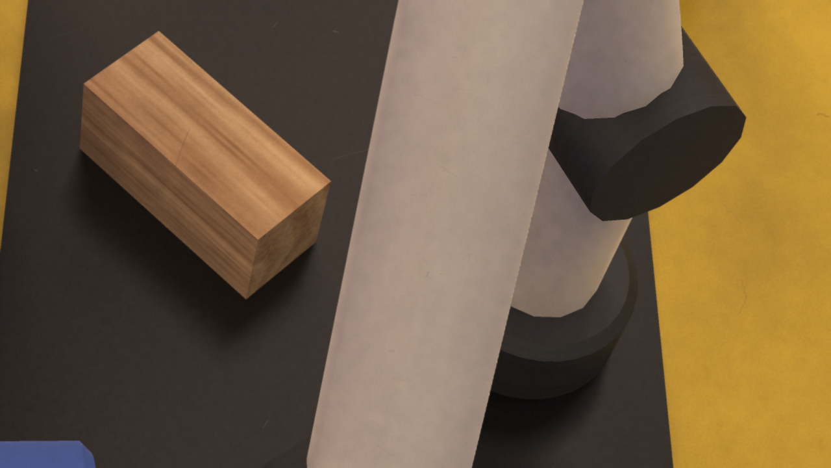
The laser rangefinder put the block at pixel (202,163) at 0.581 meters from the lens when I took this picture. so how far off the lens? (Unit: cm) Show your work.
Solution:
Distance ~ 58.1 cm (given)
Answer: 58.1 cm
